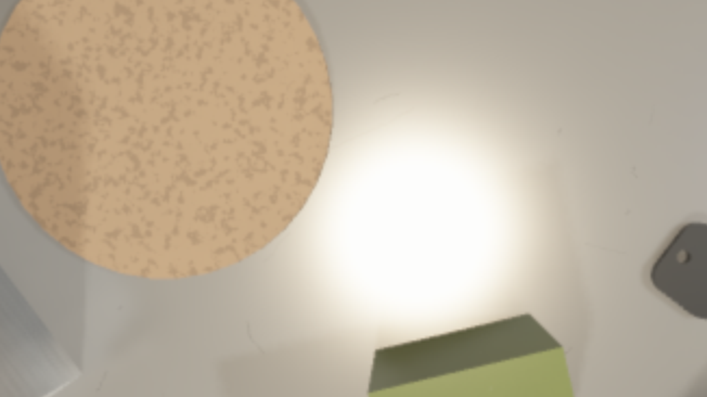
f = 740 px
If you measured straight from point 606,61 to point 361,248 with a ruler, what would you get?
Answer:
about 90 millimeters
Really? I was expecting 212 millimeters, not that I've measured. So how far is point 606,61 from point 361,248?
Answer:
about 90 millimeters
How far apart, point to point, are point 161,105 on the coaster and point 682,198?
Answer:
about 153 millimeters
